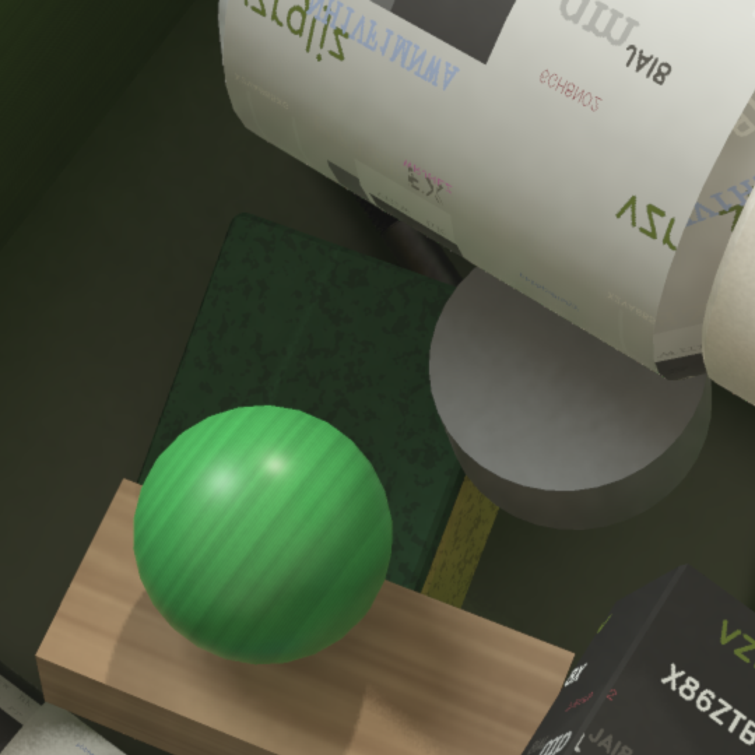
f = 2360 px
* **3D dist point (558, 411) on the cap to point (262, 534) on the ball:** 7.4 centimeters
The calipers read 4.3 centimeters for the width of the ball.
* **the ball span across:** 4.3 centimeters
